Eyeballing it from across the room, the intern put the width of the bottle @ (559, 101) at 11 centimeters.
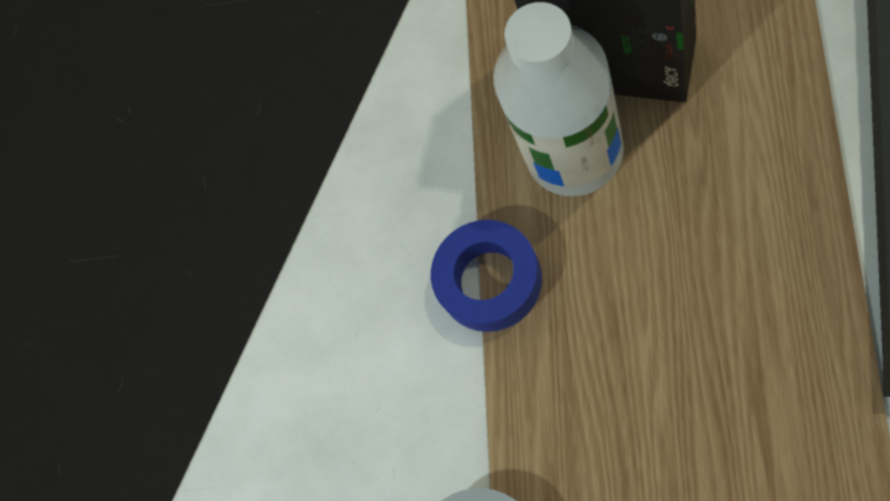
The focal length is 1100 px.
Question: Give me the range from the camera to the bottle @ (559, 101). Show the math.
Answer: Actual size ≈ 5.2 cm
Edges: (507, 119), (609, 78)
Size in pixels = sqrt((609 - 507)^2 + (119 - 78)^2) = 110 px
Depth = focal length * actual size / size in pixels = 1100 * 5.2 / 110 = 52.0 cm
